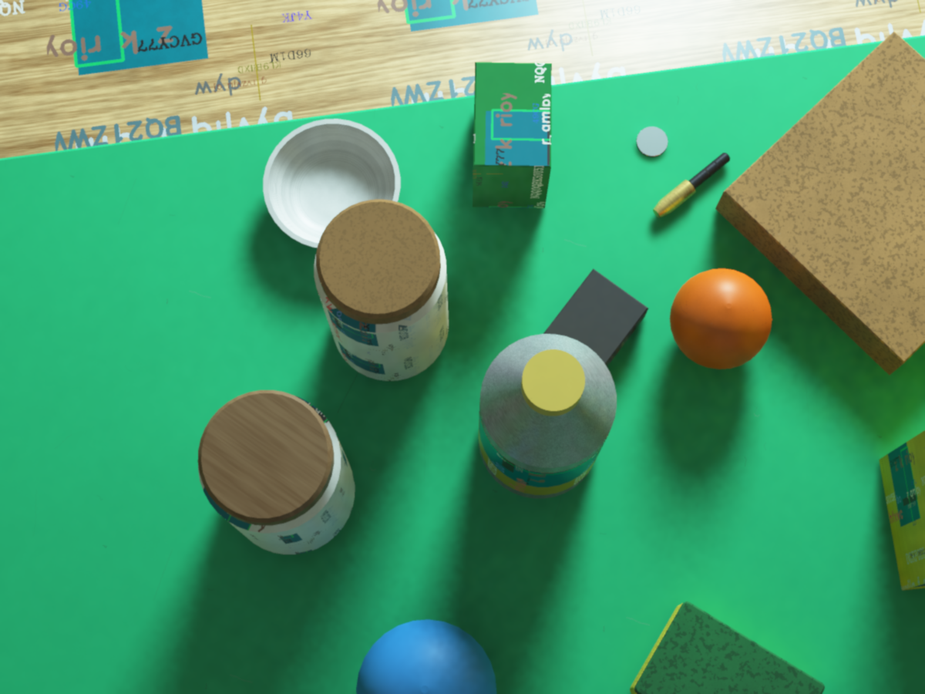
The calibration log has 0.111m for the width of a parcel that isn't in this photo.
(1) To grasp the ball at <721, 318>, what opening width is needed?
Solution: Around 0.055m, I'd say.
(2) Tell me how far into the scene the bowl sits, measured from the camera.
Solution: 0.927m, roughly.
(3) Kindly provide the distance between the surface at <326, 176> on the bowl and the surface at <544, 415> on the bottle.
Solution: That's roughly 0.252m.
